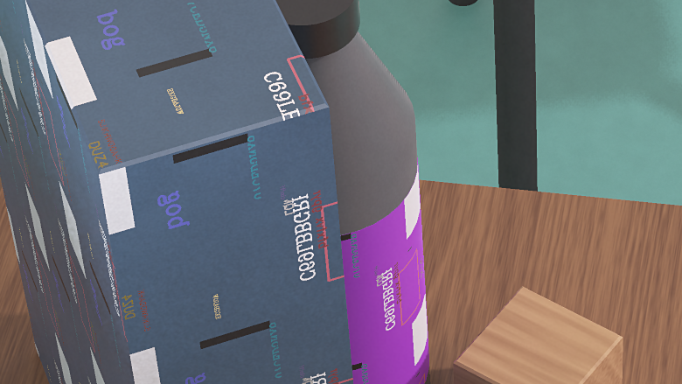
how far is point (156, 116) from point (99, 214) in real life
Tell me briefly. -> Measured point to point, point (99, 214) and point (156, 116) are 2.9 cm apart.
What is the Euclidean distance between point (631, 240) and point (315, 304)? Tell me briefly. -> Going straight from point (631, 240) to point (315, 304) covers 29.4 cm.
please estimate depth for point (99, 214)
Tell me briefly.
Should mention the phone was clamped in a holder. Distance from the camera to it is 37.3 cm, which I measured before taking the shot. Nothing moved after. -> The camera is separated from point (99, 214) by 37.3 cm.
